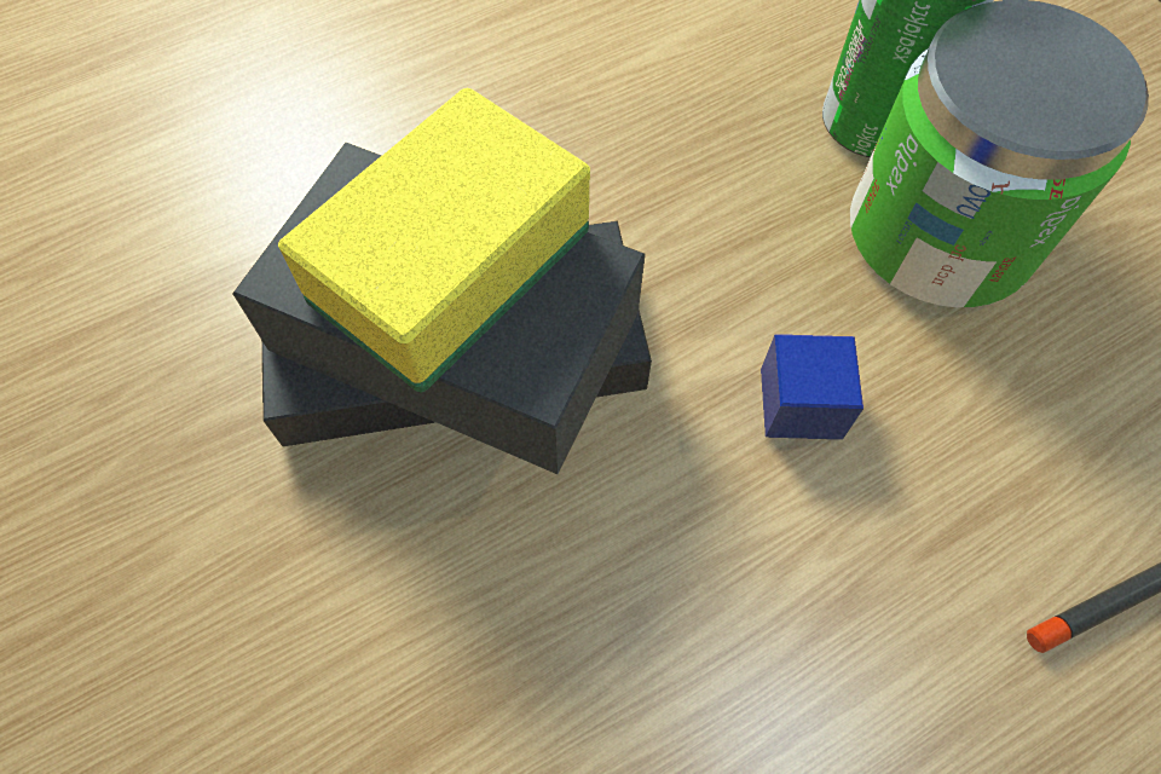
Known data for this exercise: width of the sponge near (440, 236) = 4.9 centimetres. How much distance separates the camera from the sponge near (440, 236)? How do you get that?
True size ~ 4.9 cm, as given
Opposite edges: (375, 161), (515, 303)
Size in pixels = sqrt((515 - 375)**2 + (303 - 161)**2) = 199 px
Focal length ~ 890 px
Distance = focal length * true size / size in pixels = 890 * 4.9 / 199 = 21.9 cm
